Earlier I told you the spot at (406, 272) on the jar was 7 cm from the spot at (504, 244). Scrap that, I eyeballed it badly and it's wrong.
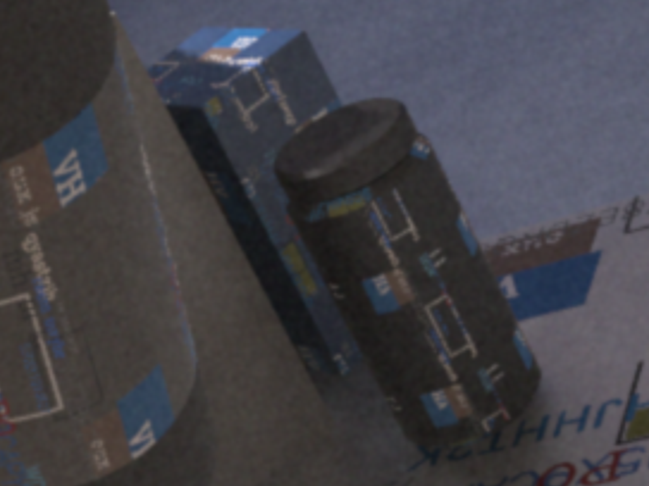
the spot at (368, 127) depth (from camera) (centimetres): 105
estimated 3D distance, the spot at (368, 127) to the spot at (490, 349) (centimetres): 11
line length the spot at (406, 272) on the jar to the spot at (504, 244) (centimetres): 20
